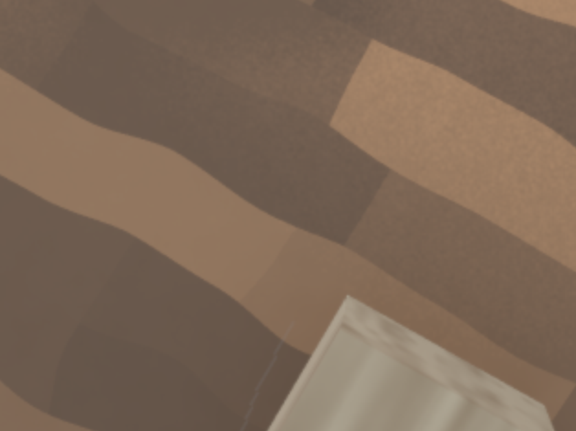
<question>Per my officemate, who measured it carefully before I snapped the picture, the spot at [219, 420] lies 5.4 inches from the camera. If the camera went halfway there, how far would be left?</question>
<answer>Going by the figure you gave, it's 2.7 inches.</answer>
